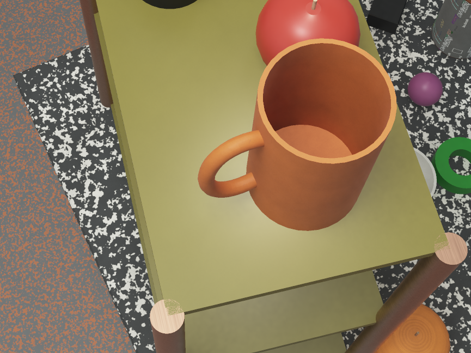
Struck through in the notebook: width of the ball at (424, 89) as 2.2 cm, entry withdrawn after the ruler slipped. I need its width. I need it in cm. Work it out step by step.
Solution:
Distance ≈ 105.0 cm
Edges: (408, 89), (442, 89)
Span in pixels = 442 - 408 = 34 px
Focal length ≈ 910 px
Physical span = distance * span in pixels / focal length = 105.0 * 34 / 910 = 3.9 cm
